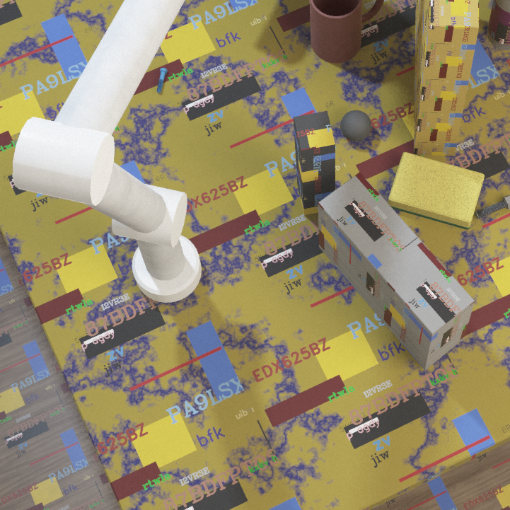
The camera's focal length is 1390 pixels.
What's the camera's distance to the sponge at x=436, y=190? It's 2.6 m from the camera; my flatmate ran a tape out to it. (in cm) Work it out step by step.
Depth: about 260.0 cm (your figure)
So the depth is 260.0 cm.
